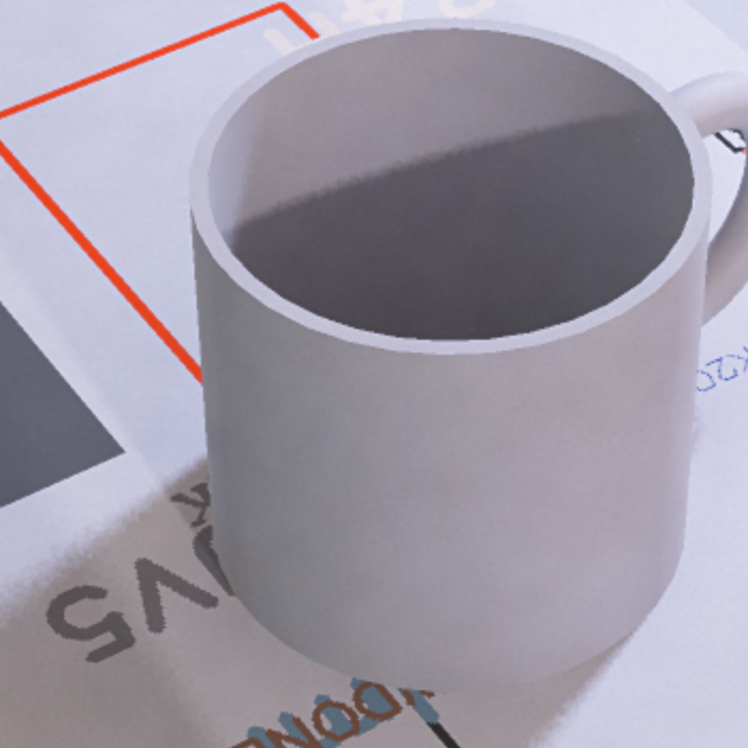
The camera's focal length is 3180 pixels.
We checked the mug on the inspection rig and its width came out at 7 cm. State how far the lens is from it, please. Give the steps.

Real size ≈ 7.0 cm (as stated)
Endpoints: (197, 297), (693, 407)
Size in the image = √((693 − 197)² + (407 − 297)²) = 508 px
Distance from the camera = focal length × real size ÷ size in the image = 3180 × 7.0 ÷ 508 = 43.8 cm
